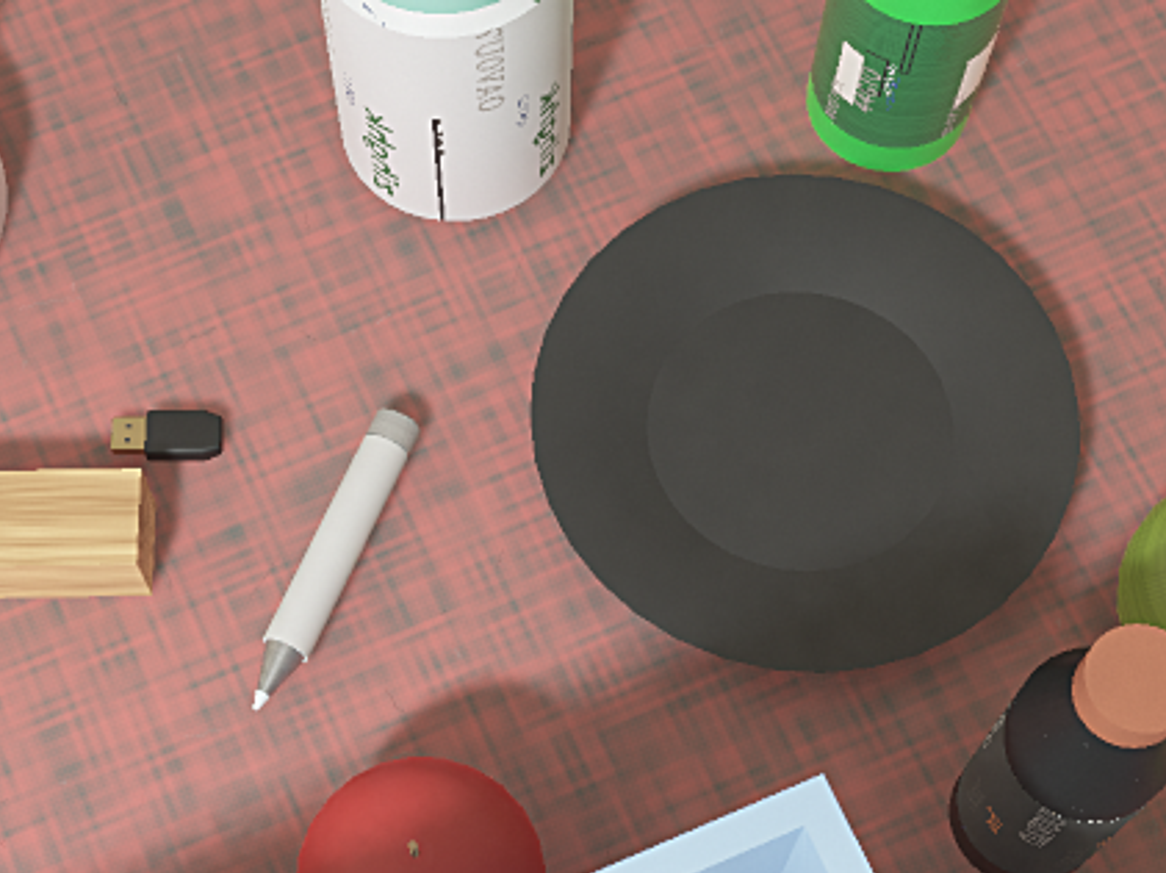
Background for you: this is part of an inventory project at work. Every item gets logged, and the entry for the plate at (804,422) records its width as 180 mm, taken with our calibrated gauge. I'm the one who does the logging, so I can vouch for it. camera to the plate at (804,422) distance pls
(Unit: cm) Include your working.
Actual size ≈ 18.0 cm (from the question)
Endpoints: (533, 424), (1078, 424)
Apparent size = 1078 - 533 = 545 px
Focal length ≈ 2060 px
Depth = focal length * actual size / apparent size = 2060 * 18.0 / 545 = 68.0 cm
